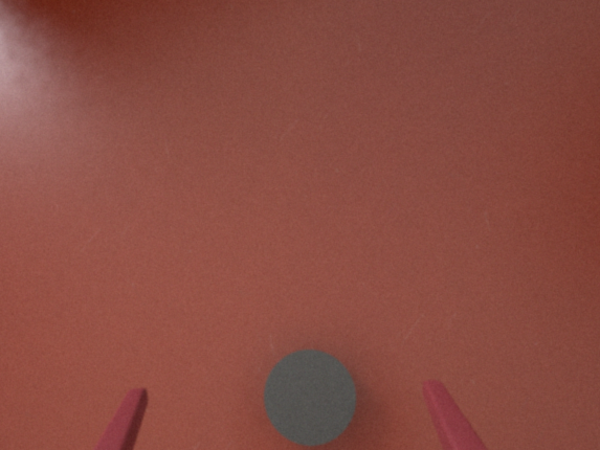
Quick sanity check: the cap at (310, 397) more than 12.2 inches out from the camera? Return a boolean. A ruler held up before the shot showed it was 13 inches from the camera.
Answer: True
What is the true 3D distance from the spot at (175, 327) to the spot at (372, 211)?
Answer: About 6.8 inches
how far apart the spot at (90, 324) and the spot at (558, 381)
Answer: About 13.4 inches
